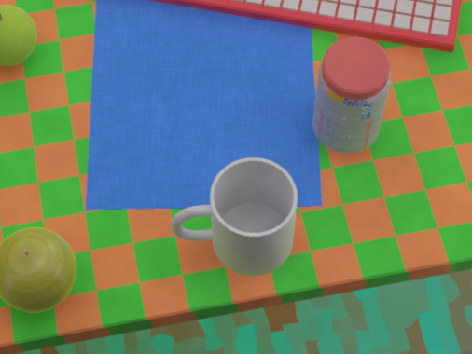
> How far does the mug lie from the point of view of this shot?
1051 mm
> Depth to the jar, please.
981 mm
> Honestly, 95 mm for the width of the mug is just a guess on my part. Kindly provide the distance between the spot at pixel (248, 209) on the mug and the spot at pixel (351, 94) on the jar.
153 mm
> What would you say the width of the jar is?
64 mm
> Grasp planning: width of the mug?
88 mm
